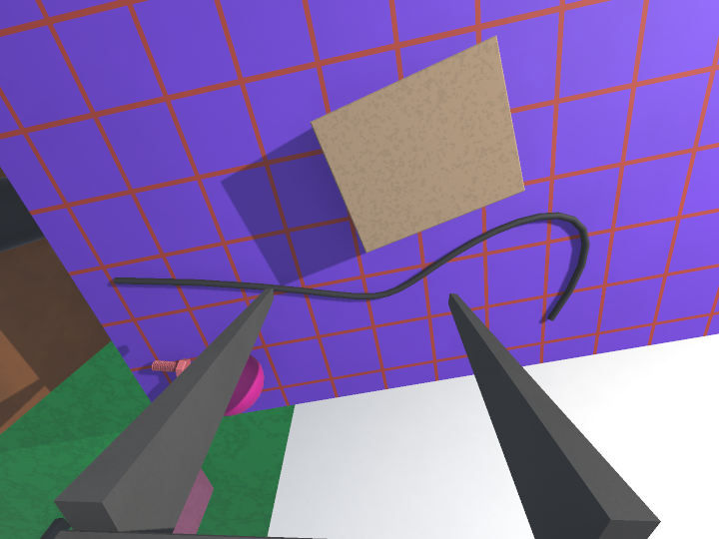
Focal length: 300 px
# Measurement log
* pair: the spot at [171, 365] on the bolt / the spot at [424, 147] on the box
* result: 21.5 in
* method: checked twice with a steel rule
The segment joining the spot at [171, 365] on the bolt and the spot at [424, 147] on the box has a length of 21.5 in.
